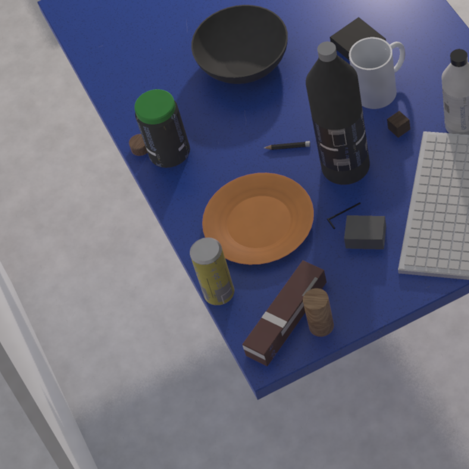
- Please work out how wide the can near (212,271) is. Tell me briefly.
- Somewhere near 0.05 meters.
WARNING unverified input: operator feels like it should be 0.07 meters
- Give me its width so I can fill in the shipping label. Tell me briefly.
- The can near (212,271): about 0.05 meters.
